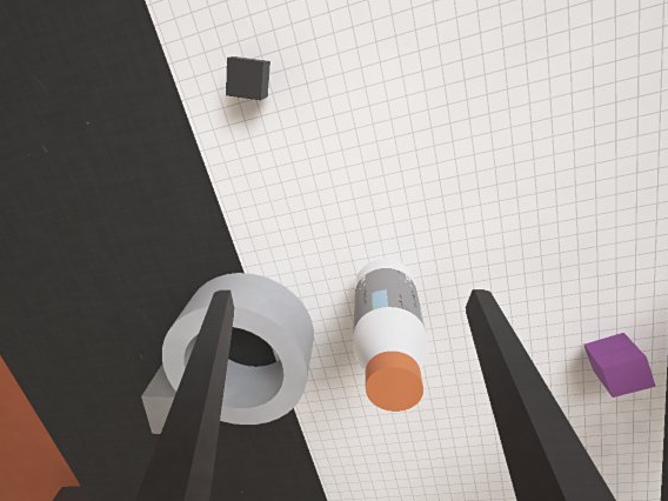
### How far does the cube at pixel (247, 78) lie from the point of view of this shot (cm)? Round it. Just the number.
25

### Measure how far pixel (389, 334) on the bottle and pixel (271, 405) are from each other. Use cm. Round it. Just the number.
13

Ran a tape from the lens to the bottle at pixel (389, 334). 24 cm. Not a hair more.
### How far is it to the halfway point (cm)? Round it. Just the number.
12

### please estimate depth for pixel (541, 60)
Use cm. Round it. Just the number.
26

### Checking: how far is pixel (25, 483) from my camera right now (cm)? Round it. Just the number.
160

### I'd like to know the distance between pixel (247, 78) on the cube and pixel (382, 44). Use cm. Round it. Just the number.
8

